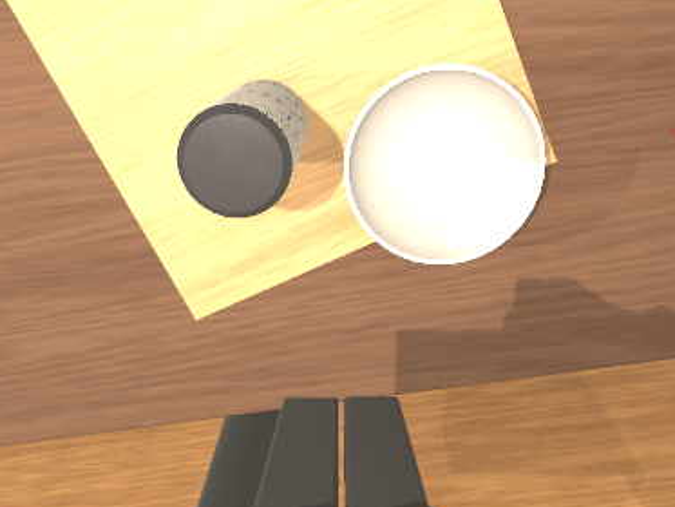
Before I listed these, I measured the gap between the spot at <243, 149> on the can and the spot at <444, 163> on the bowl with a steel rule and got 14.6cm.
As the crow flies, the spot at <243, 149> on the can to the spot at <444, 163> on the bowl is 14.6cm.
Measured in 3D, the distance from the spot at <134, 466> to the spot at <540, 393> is 51.6cm.
